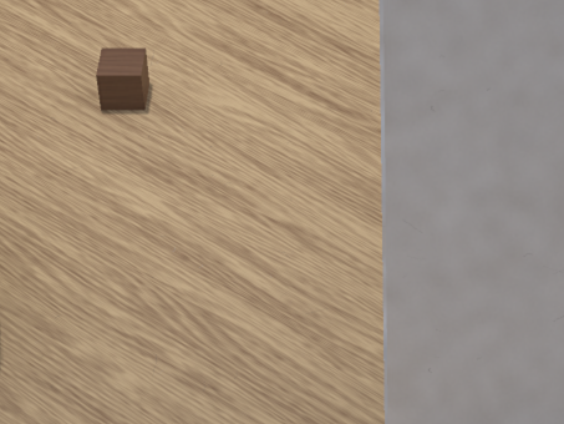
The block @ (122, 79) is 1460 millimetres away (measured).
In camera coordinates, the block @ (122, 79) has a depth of 1460 millimetres.
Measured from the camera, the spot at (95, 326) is 1311 millimetres away.
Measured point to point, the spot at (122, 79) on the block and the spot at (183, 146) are 70 millimetres apart.
